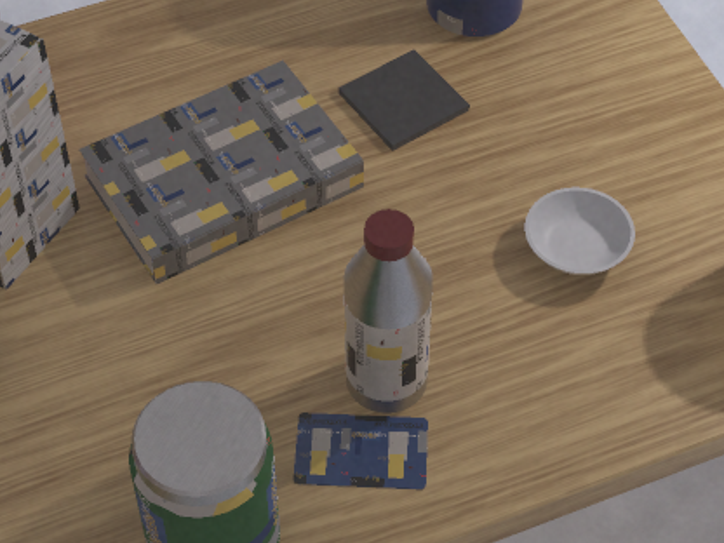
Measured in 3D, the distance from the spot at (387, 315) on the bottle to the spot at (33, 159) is 11 inches.
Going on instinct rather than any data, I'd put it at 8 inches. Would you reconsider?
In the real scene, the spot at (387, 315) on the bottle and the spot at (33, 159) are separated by 11 inches, point to point.
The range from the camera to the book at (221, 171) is 48 inches.
